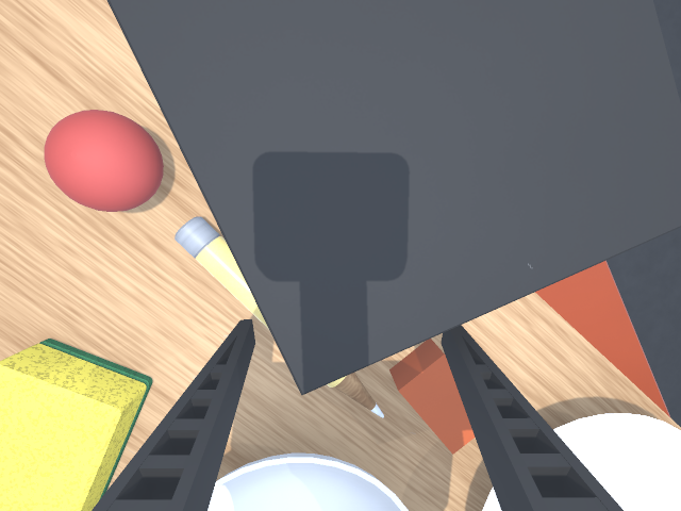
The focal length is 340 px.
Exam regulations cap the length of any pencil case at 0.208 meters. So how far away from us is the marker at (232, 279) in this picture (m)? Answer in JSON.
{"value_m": 0.167}
